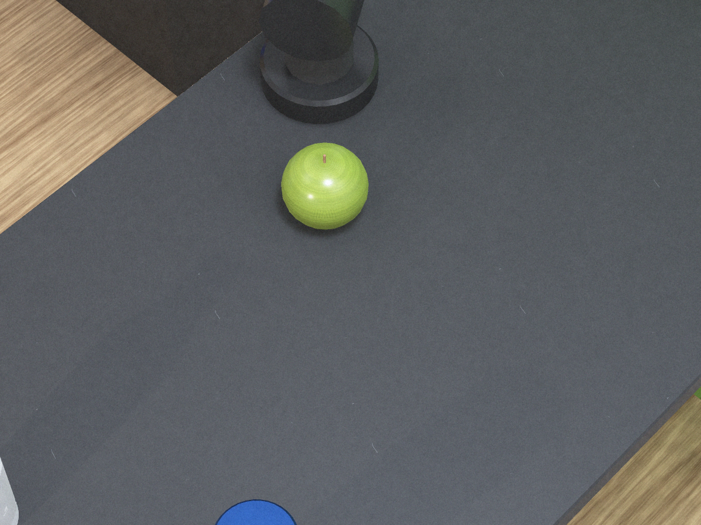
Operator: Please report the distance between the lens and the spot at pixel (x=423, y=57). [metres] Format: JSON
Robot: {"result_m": 1.75}
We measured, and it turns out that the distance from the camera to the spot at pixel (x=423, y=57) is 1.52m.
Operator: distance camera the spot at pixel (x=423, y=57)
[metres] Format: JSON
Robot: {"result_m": 1.52}
